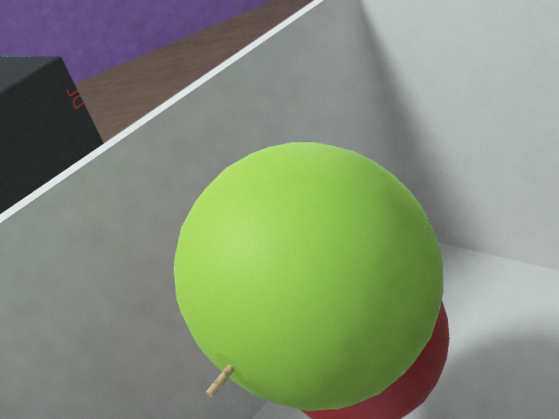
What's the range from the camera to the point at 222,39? 356.5 centimeters
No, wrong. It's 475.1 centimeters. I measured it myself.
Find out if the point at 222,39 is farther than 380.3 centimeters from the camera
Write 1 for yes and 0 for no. 1
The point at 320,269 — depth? 27.1 centimeters
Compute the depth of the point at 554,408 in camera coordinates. 46.6 centimeters
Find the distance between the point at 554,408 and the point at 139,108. 391.4 centimeters
